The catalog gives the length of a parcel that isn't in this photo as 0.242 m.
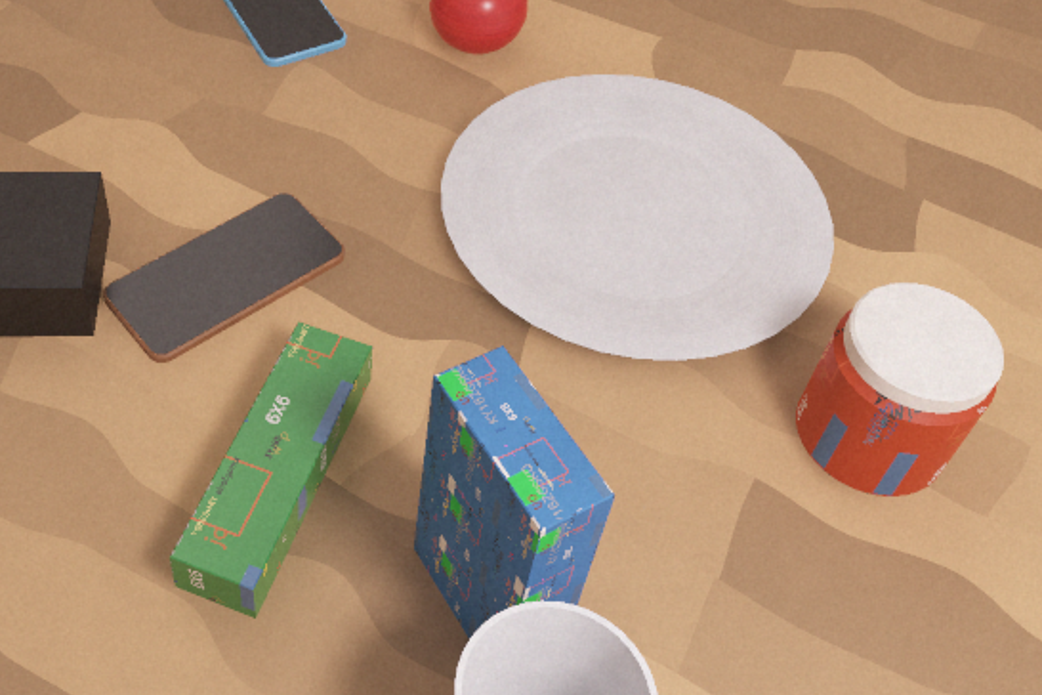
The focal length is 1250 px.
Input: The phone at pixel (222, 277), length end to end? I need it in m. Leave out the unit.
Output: 0.15
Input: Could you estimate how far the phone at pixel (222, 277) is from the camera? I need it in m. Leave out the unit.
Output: 0.819
